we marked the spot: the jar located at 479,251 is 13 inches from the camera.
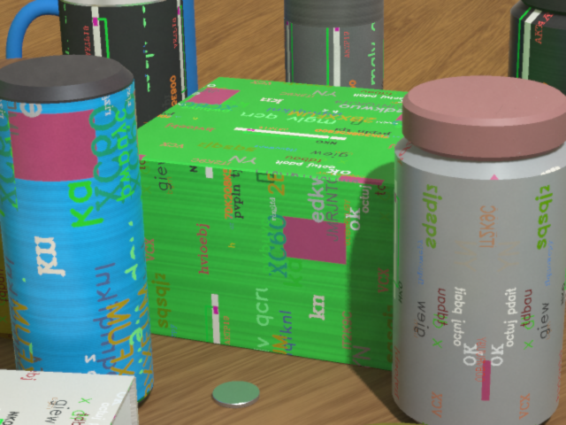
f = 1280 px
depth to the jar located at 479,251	13 inches.
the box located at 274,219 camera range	15 inches.
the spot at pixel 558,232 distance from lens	13 inches.
